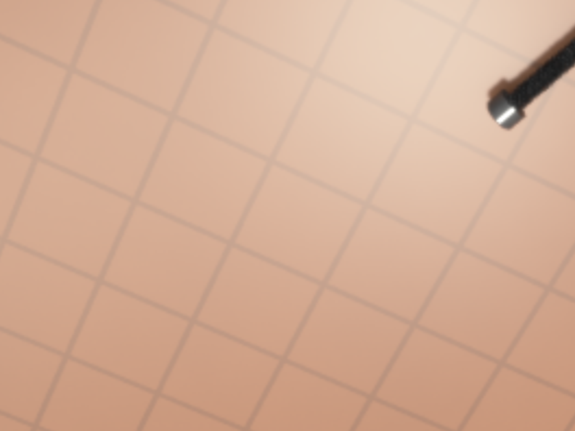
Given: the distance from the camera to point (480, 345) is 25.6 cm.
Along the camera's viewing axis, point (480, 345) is 25.6 cm out.
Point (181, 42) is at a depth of 23.5 cm.
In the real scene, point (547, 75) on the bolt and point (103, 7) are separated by 8.1 cm, point to point.
